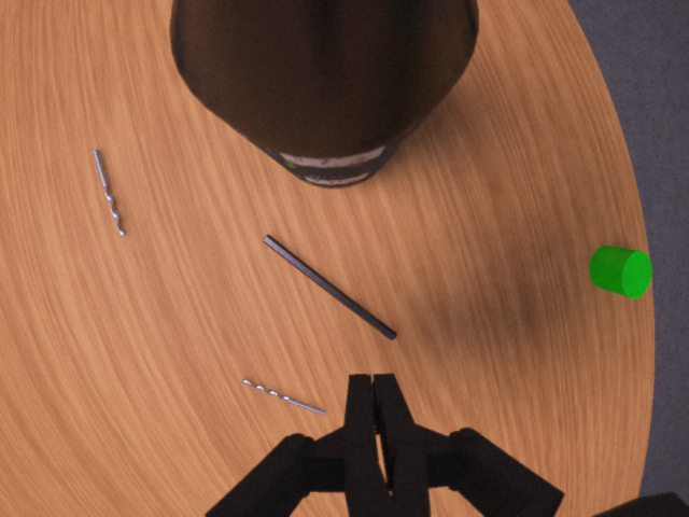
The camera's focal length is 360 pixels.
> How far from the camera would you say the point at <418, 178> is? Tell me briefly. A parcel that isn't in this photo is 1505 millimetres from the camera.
I'd estimate 172 millimetres.
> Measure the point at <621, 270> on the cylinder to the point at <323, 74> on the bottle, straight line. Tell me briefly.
Straight line: 187 millimetres.
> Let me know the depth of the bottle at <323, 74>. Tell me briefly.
It's roughly 44 millimetres from the lens.
